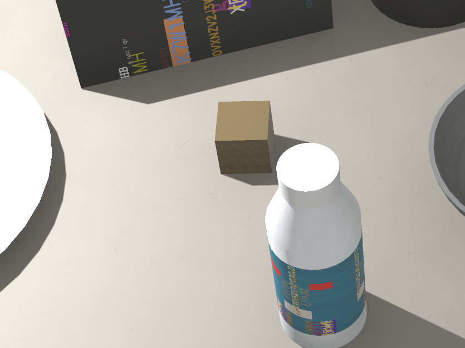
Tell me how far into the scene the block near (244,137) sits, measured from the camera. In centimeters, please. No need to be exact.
approx. 76 centimeters

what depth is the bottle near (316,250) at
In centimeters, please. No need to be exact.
approx. 63 centimeters

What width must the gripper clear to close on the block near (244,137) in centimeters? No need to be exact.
approx. 3 centimeters

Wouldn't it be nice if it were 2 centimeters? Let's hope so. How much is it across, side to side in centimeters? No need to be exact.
approx. 3 centimeters

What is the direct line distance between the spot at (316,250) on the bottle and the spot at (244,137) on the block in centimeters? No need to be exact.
approx. 15 centimeters

